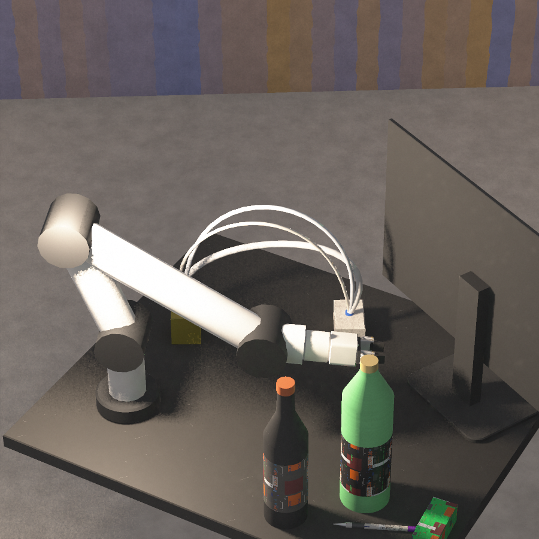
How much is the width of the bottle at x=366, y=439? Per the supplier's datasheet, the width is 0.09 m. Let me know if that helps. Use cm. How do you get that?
Actual span ≈ 9.0 cm (your figure)
So the width is 9.0 cm.
